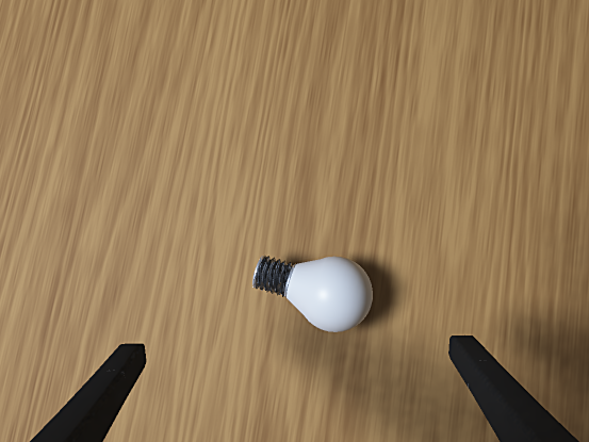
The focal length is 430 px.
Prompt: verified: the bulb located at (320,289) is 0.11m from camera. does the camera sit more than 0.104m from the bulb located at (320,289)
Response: Yep.

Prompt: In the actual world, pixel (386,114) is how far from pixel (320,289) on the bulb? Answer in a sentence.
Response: As the crow flies, pixel (320,289) on the bulb to pixel (386,114) is 0.061m.

